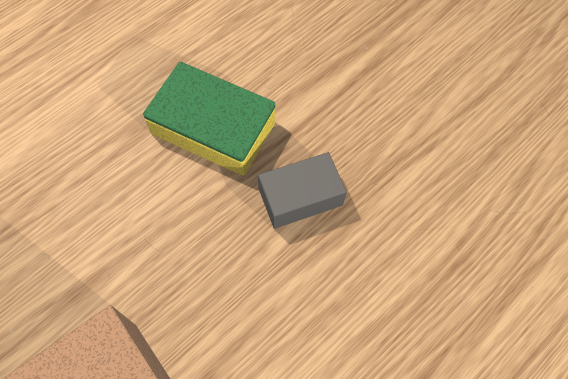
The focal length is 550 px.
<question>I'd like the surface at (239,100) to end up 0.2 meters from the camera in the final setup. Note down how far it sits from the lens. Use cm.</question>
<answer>43.6 cm</answer>
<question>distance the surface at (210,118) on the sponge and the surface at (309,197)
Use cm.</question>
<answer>10.1 cm</answer>
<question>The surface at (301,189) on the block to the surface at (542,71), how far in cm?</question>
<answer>25.8 cm</answer>
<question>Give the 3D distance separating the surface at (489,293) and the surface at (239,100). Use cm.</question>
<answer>24.2 cm</answer>
